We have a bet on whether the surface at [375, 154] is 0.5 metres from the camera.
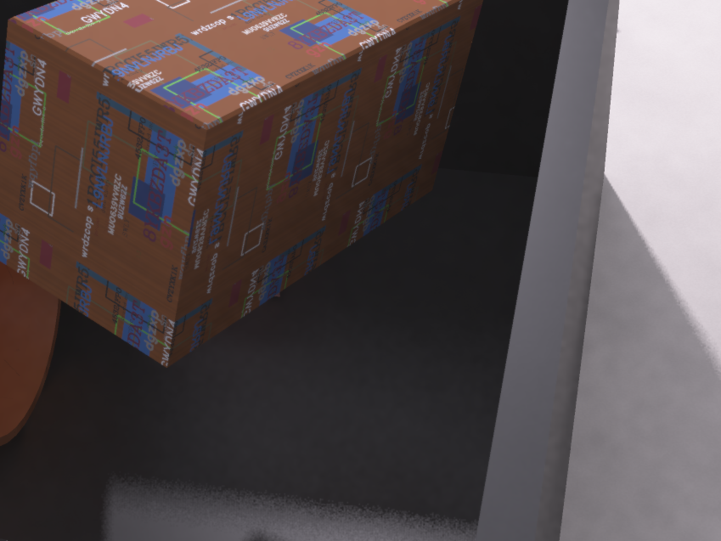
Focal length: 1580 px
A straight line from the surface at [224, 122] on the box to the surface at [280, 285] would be 0.08 metres long.
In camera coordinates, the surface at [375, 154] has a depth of 0.445 metres.
